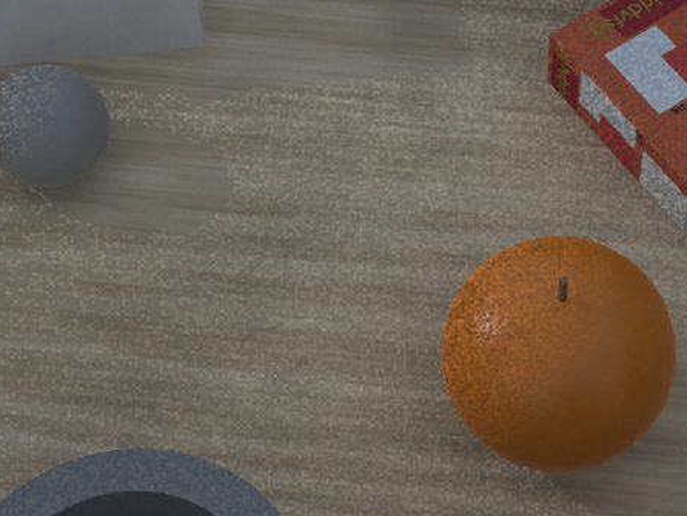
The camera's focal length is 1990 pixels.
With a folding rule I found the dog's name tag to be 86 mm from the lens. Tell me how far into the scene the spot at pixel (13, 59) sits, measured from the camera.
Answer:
About 706 mm.
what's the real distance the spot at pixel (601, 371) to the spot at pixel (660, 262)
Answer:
About 96 mm.
